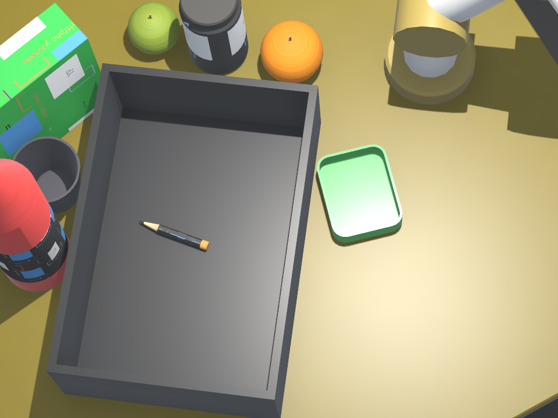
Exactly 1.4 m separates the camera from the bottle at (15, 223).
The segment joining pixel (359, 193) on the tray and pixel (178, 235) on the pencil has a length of 0.17 m.
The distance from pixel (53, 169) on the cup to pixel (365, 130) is 0.3 m.
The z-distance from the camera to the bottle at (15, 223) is 1.4 m.
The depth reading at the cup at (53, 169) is 1.61 m.
